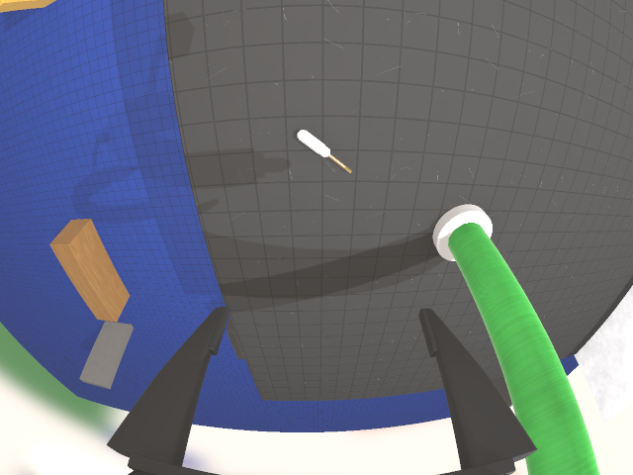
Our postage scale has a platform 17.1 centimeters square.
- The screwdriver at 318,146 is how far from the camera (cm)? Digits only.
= 31.2
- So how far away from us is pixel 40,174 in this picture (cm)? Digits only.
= 123.3
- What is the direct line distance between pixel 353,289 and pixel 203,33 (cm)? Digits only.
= 40.9
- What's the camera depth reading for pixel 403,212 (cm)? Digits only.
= 37.9
